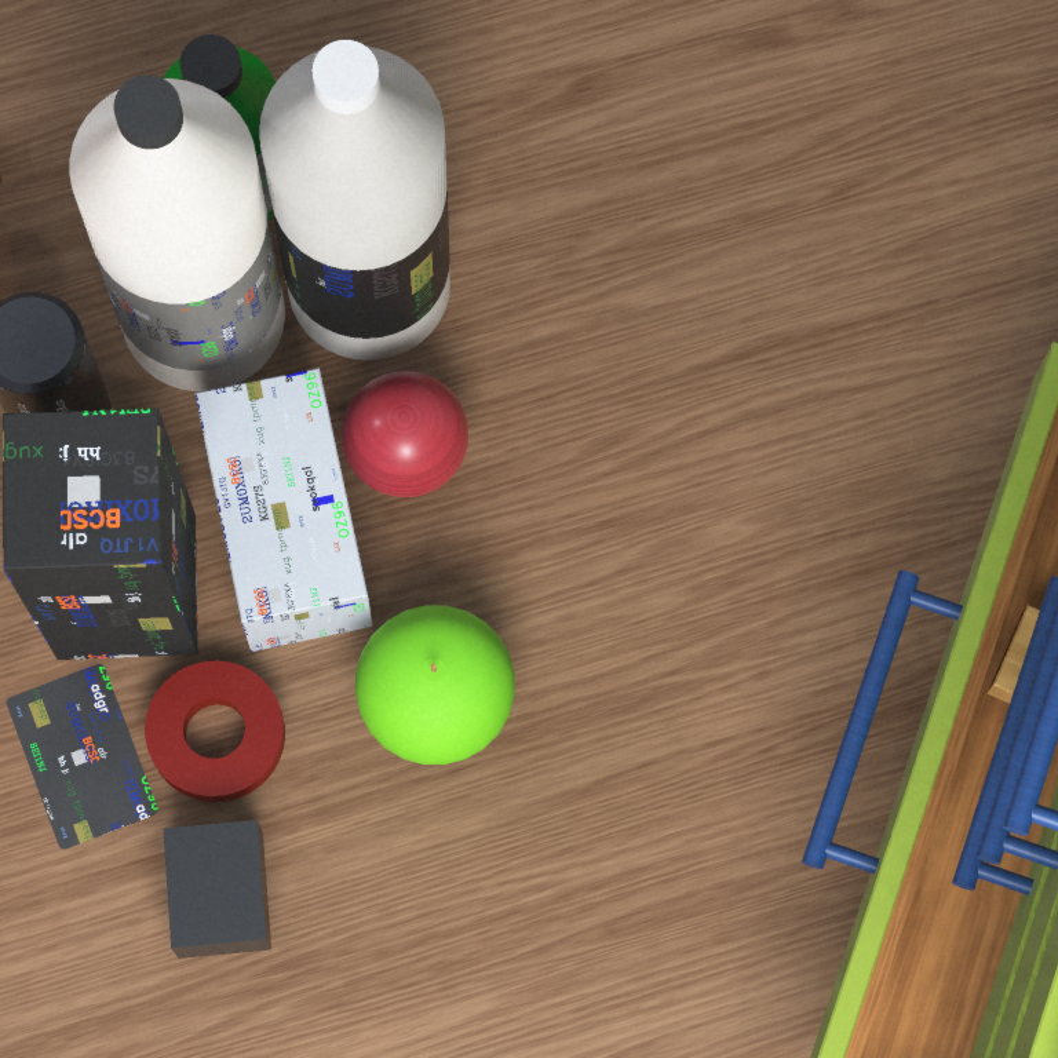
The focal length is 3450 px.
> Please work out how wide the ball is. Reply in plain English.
For the ball, the width is 0.07 metres.
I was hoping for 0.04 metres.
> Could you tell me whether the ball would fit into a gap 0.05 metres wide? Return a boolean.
False
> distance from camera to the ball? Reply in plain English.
The distance from the camera to the ball is 1.78 metres.
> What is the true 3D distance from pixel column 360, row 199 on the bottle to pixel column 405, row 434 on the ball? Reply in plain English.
Straight-line distance, pixel column 360, row 199 on the bottle to pixel column 405, row 434 on the ball: 0.19 metres.
